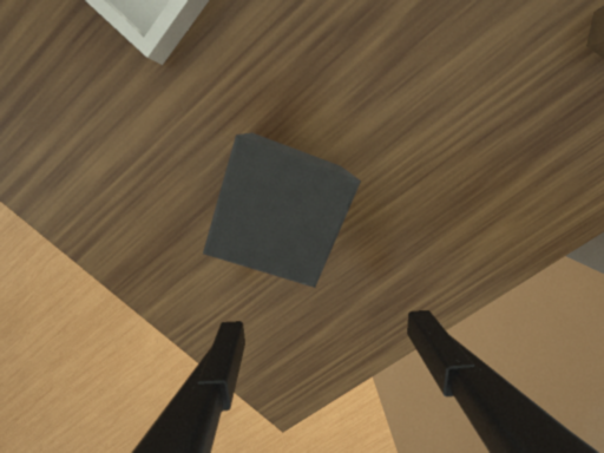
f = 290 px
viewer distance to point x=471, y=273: 0.14 m.
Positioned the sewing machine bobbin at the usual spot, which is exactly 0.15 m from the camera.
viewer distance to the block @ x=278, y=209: 0.09 m.
